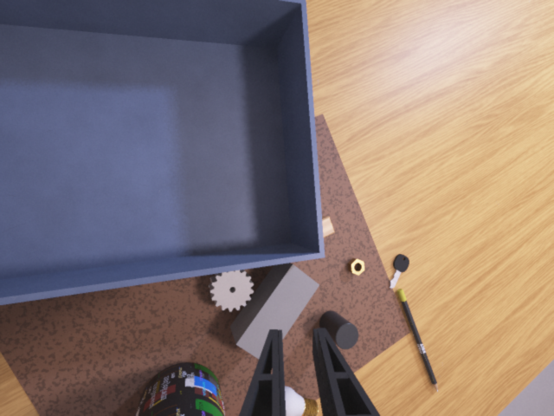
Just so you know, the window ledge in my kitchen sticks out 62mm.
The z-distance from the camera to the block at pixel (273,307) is 257mm.
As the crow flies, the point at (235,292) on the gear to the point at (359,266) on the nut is 147mm.
